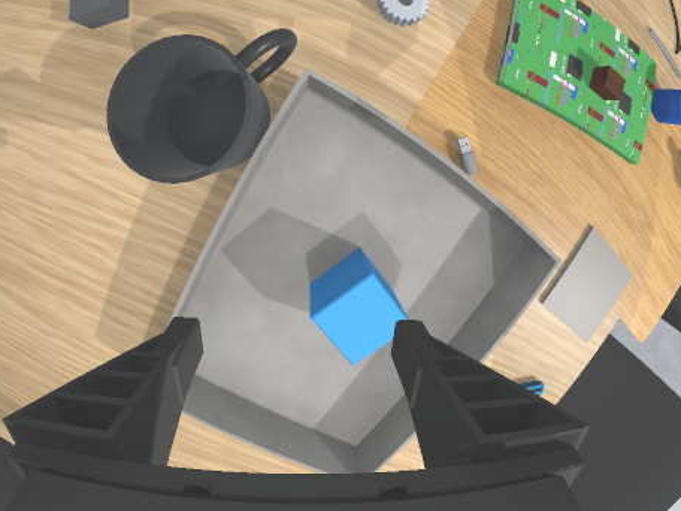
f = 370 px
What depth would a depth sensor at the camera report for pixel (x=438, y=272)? 12.1 inches
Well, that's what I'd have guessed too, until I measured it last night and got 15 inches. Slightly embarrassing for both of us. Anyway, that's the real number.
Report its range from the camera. 15 inches
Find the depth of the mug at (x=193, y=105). 12.2 inches
